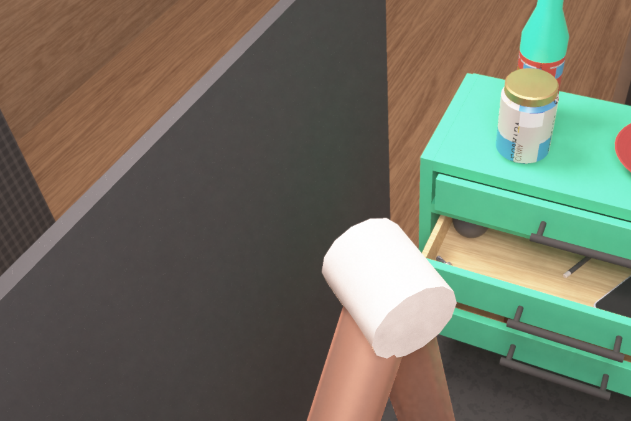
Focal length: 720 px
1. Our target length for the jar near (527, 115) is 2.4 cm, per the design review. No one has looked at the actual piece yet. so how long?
12.4 cm.
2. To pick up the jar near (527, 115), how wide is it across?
7 cm.
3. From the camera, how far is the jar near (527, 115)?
90.5 cm.
